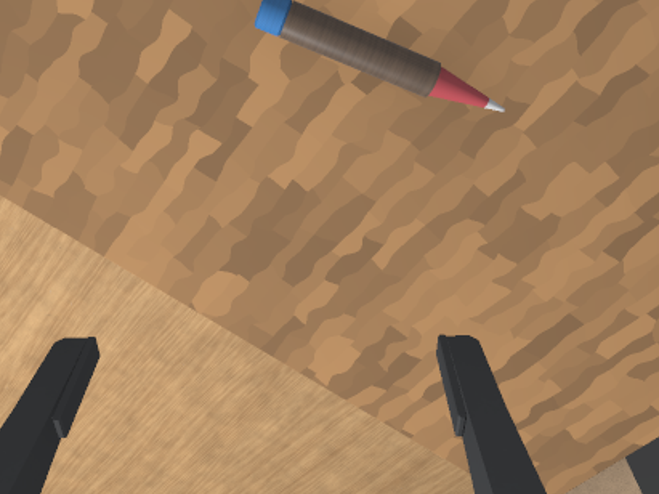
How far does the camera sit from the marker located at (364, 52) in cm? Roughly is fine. 25 centimeters
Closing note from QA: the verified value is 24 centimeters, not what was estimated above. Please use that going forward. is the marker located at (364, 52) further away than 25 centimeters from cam no
